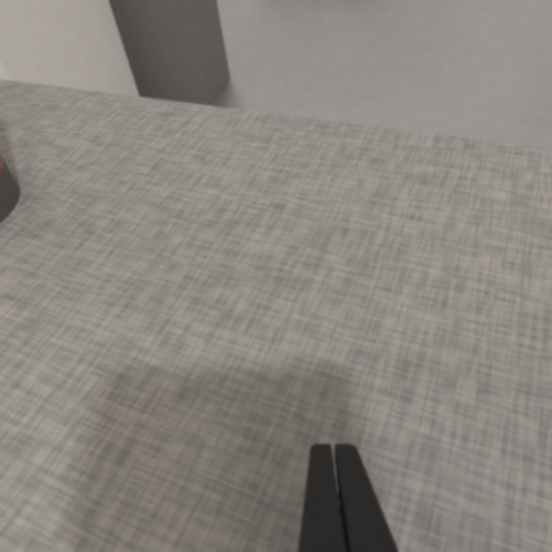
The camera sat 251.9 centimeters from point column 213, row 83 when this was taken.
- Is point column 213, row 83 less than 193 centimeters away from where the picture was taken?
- No
